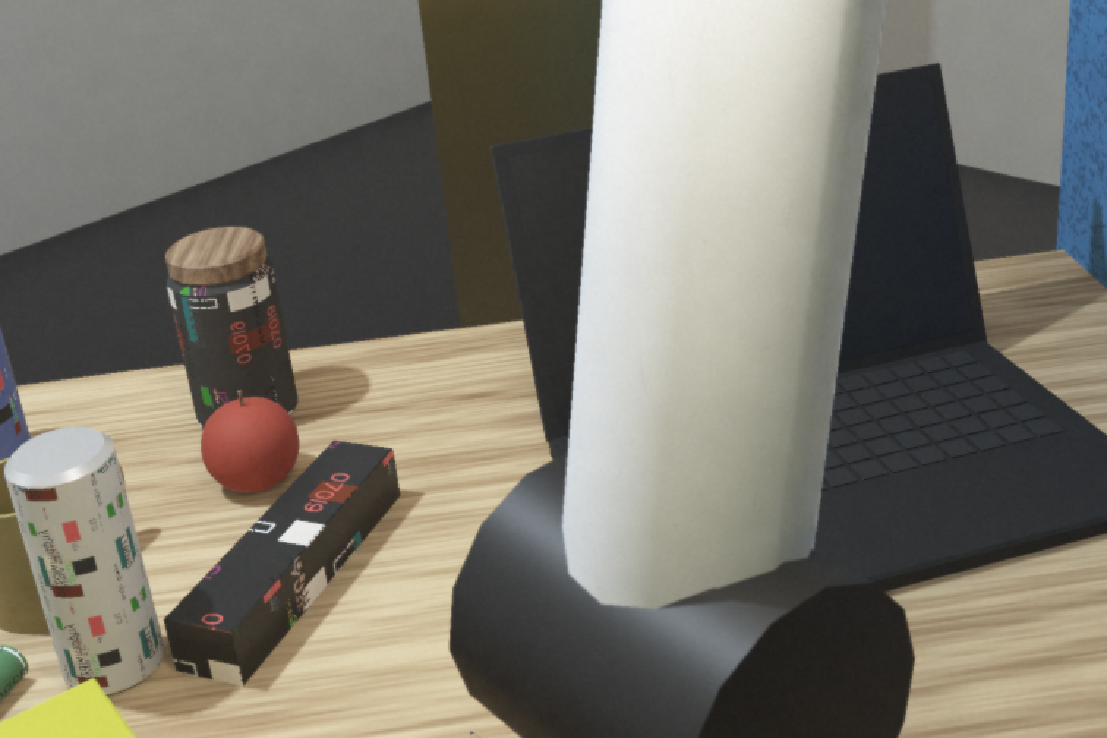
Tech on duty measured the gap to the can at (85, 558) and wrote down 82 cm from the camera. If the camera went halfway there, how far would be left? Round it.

41 cm.

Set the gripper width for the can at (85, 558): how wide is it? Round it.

About 6 cm.

